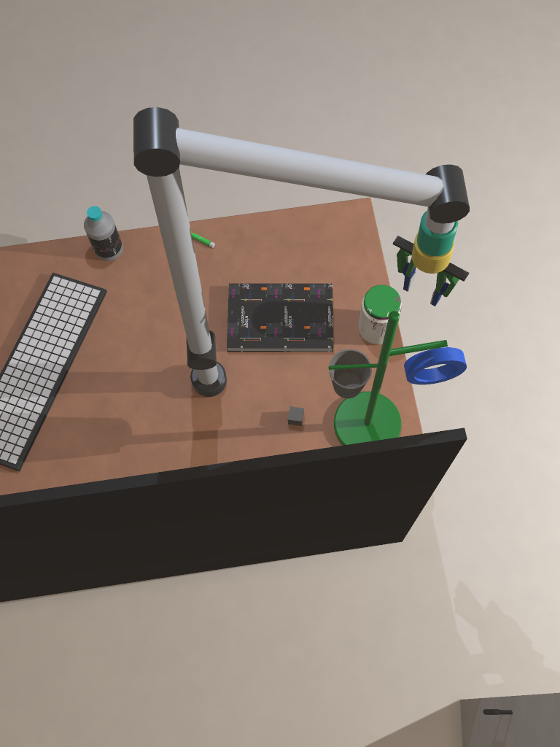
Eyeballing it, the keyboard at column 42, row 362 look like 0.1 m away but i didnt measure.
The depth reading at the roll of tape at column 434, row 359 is 1.37 m.
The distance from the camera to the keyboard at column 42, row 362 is 1.75 m.
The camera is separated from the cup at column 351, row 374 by 1.53 m.
